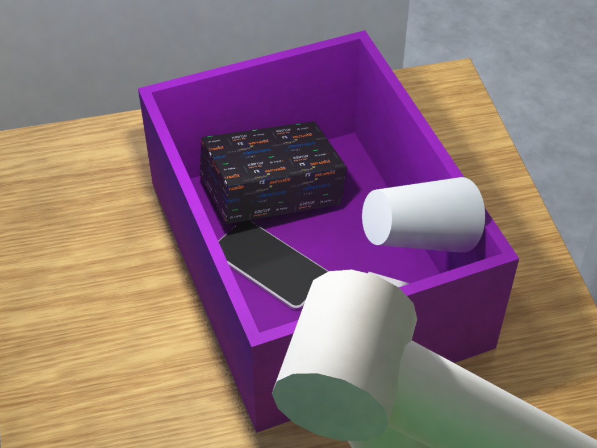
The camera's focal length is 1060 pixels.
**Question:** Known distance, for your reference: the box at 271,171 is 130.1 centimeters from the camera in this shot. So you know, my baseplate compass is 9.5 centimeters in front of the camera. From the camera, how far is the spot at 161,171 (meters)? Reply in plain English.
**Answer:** The depth is 1.295 meters.

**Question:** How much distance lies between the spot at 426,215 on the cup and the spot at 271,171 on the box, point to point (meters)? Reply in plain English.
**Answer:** I get 0.261 meters.

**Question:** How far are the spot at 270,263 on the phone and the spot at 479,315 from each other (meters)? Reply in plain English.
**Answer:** I get 0.278 meters.

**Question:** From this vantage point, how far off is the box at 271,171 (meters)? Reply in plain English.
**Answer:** That's given as 1.301 meters.

